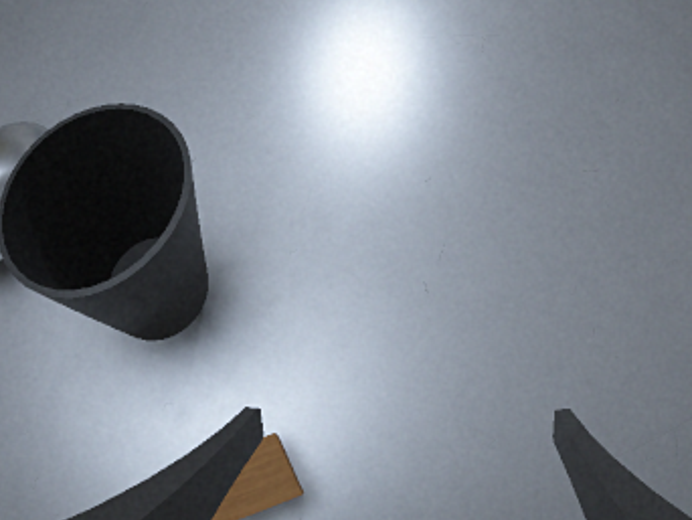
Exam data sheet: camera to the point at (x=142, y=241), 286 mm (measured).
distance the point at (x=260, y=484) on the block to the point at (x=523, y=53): 374 mm
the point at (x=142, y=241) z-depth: 286 mm
